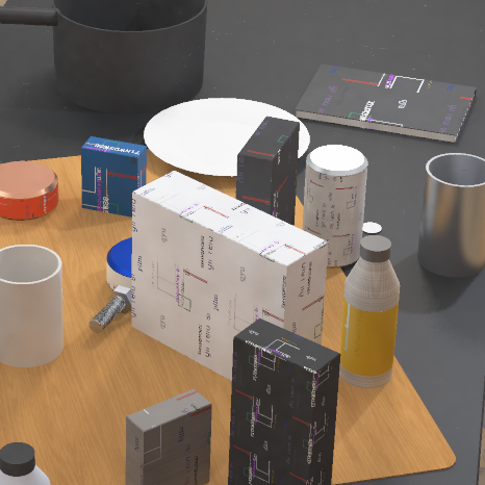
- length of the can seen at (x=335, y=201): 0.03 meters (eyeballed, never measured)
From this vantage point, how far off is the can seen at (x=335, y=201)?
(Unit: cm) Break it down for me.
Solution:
Actual size ≈ 13.4 cm
Endpoints: (329, 268), (338, 145)
Apparent size = √((338 - 329)² + (268 - 145)²) = 123 px
Focal length ≈ 1840 px
Depth = focal length · actual size / apparent size = 1840 · 13.4 / 123 = 200.5 cm
